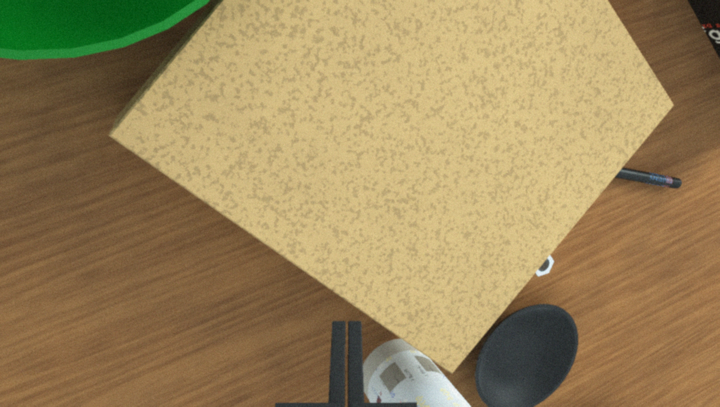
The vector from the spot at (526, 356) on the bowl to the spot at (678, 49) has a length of 0.251 m.
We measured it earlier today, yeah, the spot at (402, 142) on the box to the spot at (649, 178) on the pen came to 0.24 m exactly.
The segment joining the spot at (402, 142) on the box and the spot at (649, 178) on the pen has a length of 0.24 m.
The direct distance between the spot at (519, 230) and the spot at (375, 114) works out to 0.113 m.
